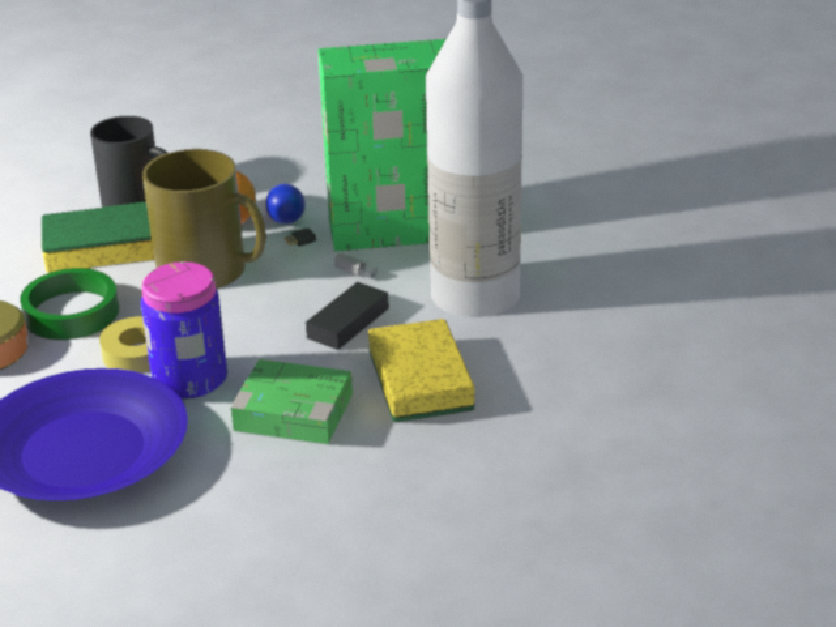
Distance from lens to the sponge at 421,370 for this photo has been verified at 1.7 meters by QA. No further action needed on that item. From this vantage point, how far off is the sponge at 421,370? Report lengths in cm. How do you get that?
Depth = 170.0 cm (your figure)
So the depth is 170.0 cm.
